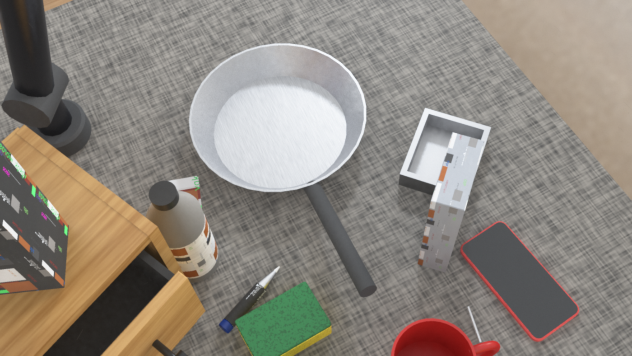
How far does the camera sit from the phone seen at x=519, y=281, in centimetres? 88.6 cm
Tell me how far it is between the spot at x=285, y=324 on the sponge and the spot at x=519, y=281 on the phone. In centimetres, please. 29.2 cm
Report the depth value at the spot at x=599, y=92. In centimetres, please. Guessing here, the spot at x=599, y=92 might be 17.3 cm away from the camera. 112.4 cm
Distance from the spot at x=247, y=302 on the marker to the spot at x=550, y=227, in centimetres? 39.7 cm
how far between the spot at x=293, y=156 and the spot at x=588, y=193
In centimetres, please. 39.5 cm
